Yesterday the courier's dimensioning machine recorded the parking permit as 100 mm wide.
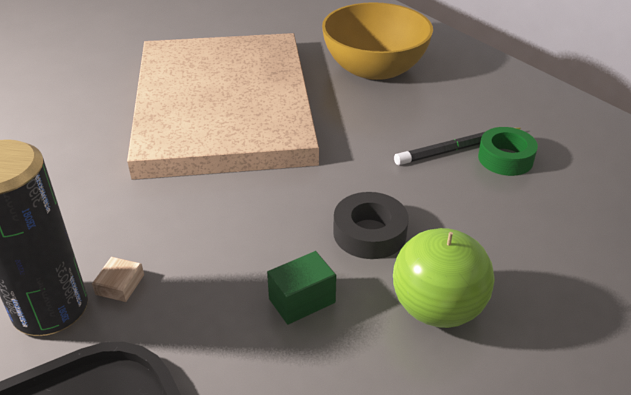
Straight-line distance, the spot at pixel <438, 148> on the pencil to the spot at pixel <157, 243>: 267 mm.
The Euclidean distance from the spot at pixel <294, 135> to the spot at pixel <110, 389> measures 281 mm.
